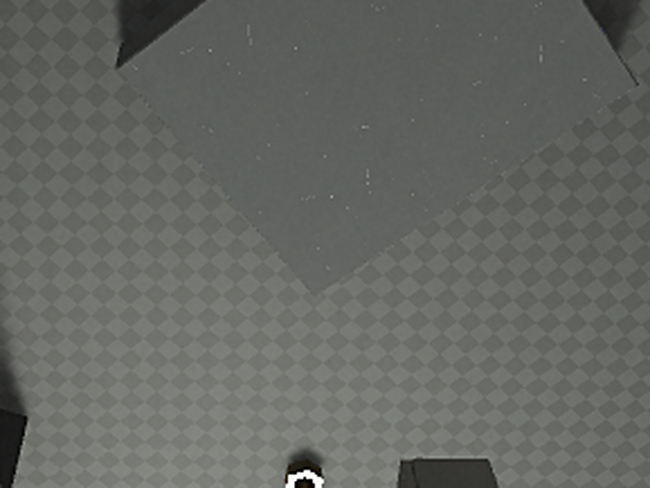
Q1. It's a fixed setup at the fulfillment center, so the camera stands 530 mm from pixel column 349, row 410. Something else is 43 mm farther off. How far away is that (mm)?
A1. 573

